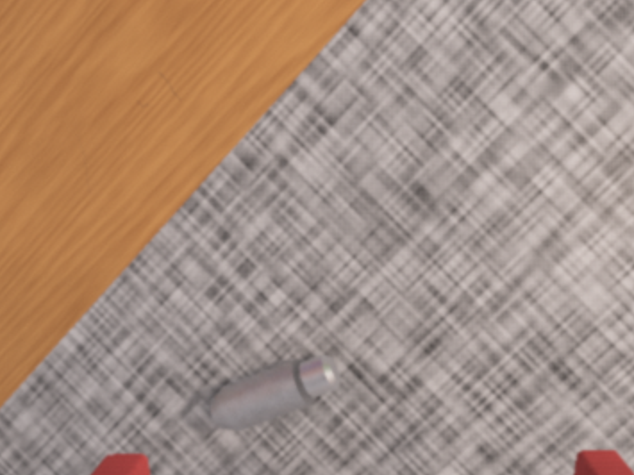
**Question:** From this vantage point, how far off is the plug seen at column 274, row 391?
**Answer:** 0.196 m

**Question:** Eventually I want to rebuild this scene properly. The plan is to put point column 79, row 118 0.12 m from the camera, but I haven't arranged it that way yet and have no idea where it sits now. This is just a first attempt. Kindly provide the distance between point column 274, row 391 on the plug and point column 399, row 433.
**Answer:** 0.056 m

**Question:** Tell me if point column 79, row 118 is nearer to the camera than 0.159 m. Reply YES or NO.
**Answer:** NO

